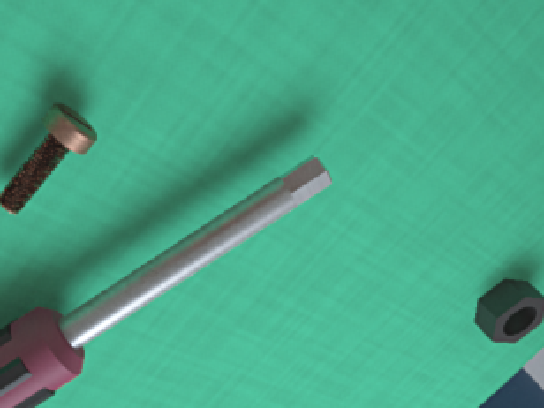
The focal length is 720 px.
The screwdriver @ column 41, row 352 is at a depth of 16cm.
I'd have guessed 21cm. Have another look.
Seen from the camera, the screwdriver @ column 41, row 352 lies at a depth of 16cm.
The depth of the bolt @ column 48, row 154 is 14.5cm.
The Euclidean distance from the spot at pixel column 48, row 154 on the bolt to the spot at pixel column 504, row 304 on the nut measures 16.1cm.
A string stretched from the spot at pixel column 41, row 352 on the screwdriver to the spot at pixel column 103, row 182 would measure 4.2cm.
